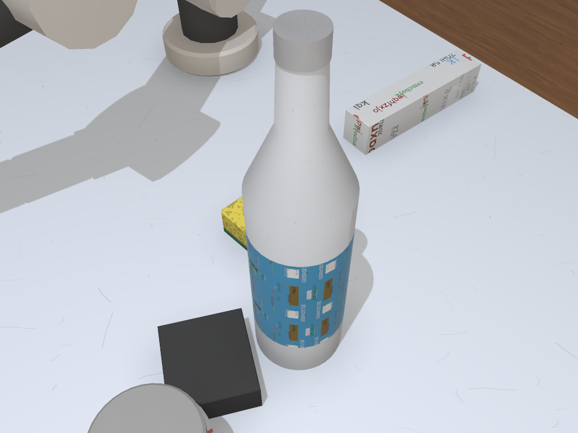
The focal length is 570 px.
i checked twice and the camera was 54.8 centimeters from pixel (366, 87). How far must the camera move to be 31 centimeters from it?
23.8 centimeters

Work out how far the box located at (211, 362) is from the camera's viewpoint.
about 33.8 centimeters

